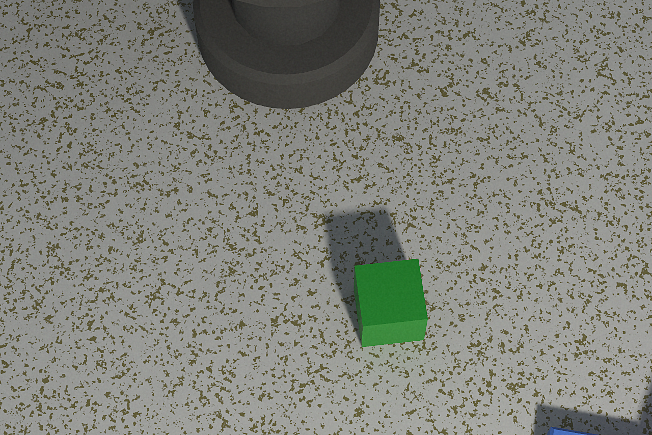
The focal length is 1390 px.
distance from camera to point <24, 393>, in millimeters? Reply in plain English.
Looks like 699mm.
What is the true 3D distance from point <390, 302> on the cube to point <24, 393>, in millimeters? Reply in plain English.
They're about 191mm apart.
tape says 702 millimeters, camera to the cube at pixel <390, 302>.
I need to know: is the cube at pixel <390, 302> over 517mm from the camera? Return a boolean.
True
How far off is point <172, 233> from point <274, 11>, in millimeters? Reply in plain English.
It comes to 132mm.
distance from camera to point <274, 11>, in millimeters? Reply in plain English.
728mm from the camera.
